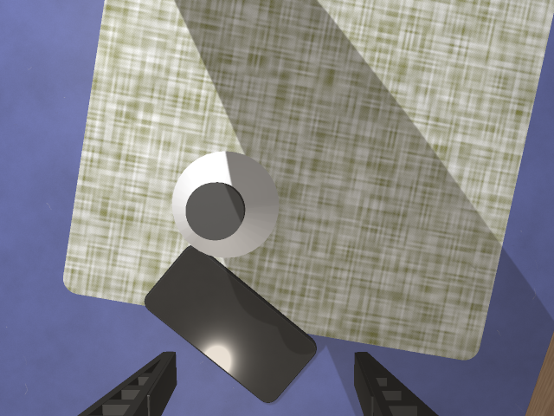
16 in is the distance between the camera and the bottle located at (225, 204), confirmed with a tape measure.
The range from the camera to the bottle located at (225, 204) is 16 in.
